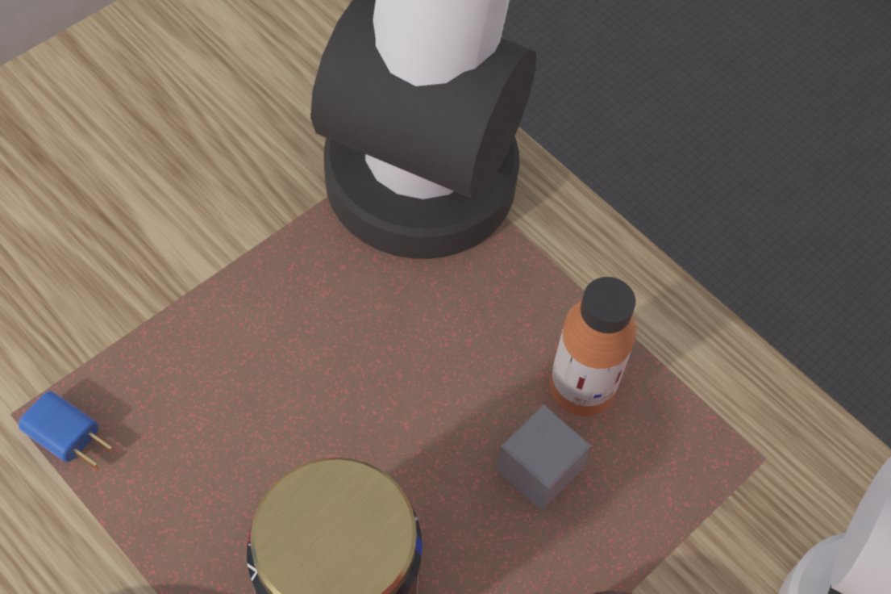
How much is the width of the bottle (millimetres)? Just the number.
41
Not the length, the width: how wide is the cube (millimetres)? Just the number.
44
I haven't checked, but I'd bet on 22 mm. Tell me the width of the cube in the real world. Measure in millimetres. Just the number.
44
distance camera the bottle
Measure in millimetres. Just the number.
726
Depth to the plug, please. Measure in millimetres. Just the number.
742
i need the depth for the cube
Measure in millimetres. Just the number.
738
